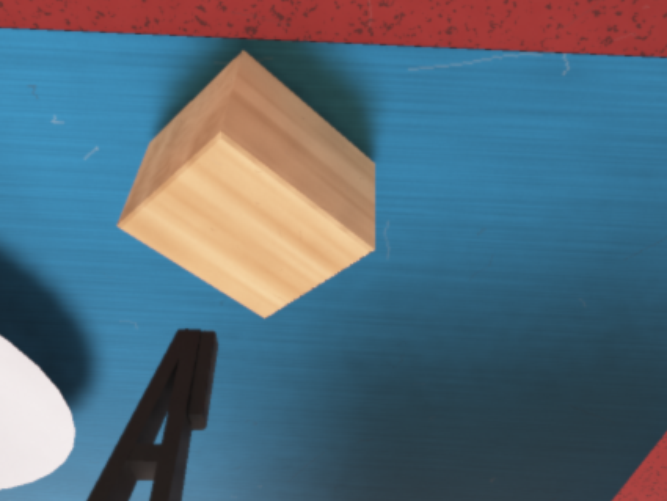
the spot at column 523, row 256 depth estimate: 200 mm
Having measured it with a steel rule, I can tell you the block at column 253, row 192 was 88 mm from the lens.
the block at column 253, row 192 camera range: 88 mm
